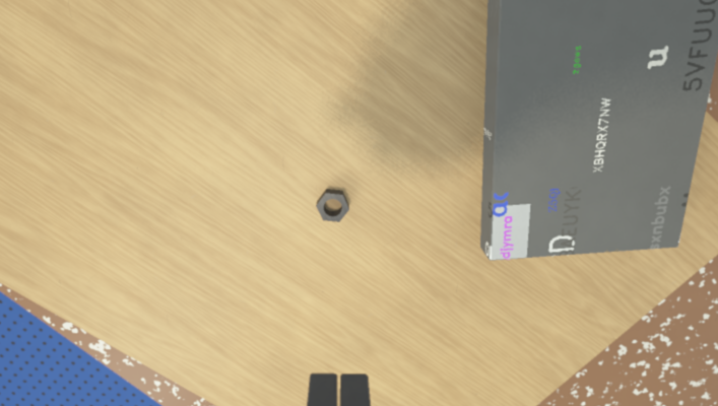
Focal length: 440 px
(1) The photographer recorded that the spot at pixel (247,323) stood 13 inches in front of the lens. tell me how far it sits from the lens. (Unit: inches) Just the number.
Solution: 13
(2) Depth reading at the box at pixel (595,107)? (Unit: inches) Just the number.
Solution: 10.4
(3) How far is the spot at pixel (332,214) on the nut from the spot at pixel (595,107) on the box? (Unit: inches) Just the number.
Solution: 6.6
